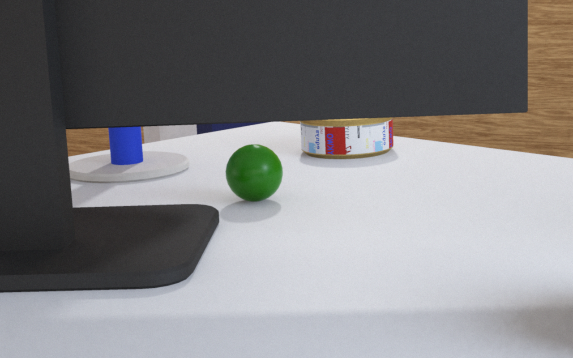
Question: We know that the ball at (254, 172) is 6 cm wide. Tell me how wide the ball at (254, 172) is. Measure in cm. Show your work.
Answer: Actual size = 6.0 cm, as given
So the width is 6.0 cm.
